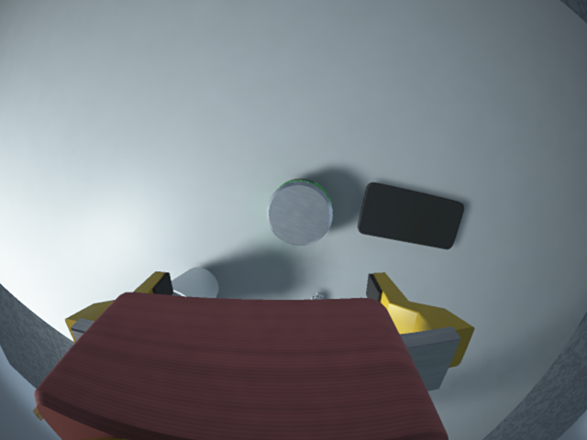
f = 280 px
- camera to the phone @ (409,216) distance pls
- About 358 mm.
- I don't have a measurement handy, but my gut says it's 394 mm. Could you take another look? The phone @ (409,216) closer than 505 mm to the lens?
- Yes.
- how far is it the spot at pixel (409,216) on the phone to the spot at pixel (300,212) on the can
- About 151 mm.
